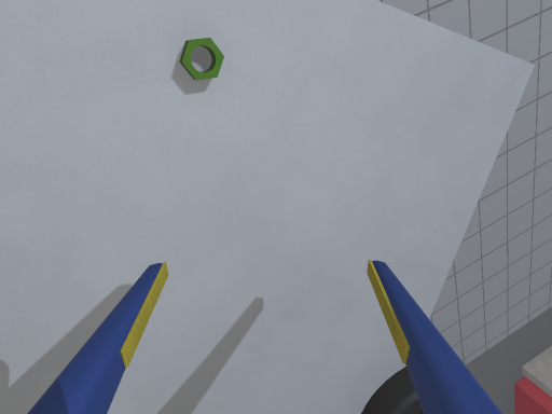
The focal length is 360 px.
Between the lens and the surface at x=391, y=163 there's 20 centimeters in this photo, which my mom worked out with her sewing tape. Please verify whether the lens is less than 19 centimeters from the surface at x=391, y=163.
no
